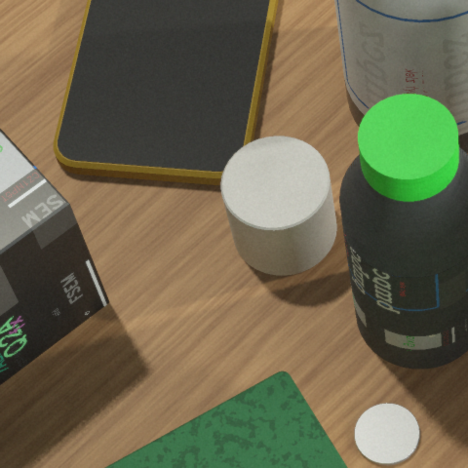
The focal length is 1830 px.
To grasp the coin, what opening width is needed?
2.2 cm
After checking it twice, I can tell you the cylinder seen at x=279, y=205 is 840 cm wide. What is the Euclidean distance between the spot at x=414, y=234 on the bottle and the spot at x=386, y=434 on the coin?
9.4 cm
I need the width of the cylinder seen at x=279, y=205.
840 cm can't be right. It looks like about 3.7 cm.
